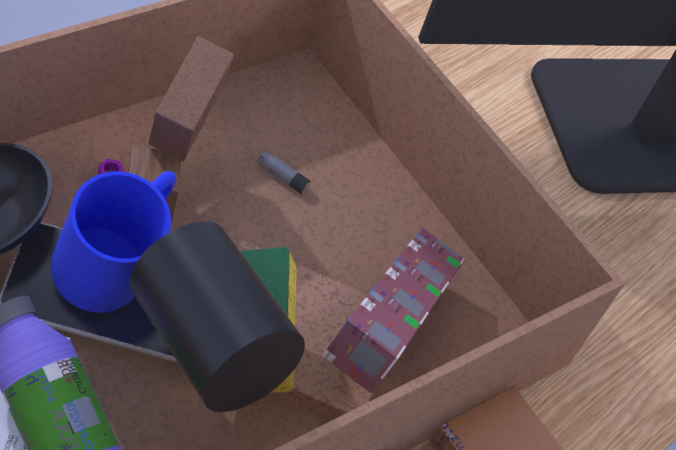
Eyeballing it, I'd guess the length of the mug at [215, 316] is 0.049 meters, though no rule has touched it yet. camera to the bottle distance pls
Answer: 0.854 meters
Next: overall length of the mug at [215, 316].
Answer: 0.126 meters
